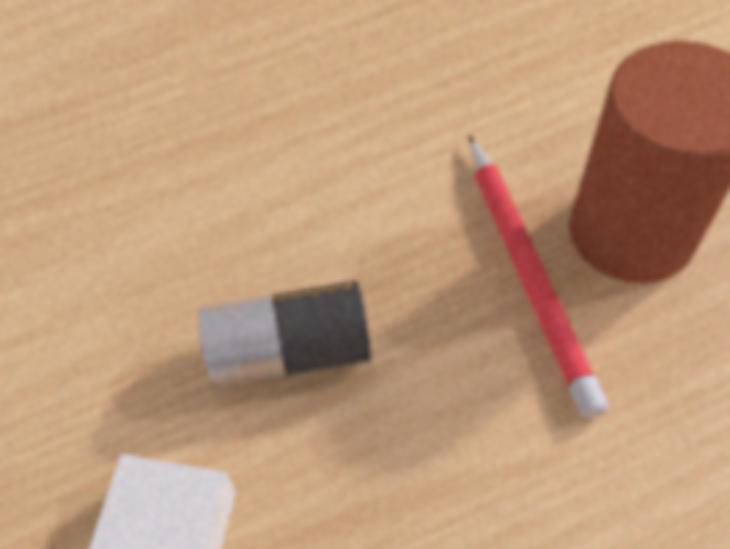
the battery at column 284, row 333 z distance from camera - 25.6 cm
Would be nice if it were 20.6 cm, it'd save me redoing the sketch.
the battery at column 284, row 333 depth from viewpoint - 25.6 cm
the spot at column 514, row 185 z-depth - 31.5 cm
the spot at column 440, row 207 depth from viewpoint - 31.1 cm
